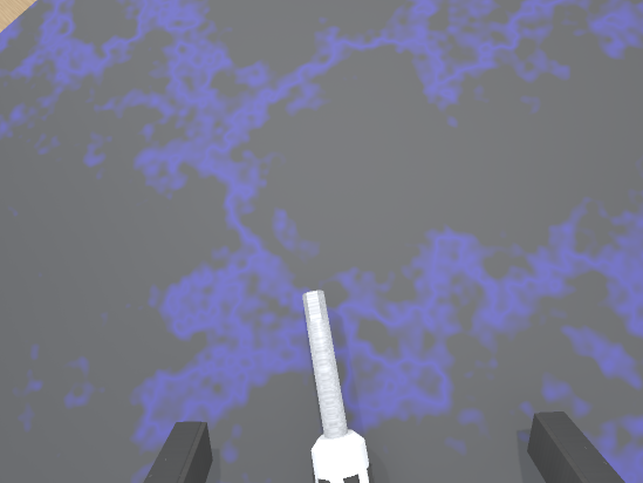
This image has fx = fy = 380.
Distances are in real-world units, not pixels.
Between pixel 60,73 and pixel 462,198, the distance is 0.19 meters.
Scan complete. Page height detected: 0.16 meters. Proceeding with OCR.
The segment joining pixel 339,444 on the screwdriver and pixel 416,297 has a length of 0.06 meters.
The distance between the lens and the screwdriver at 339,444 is 0.11 meters.
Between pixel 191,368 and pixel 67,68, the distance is 0.15 meters.
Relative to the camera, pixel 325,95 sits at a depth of 0.16 meters.
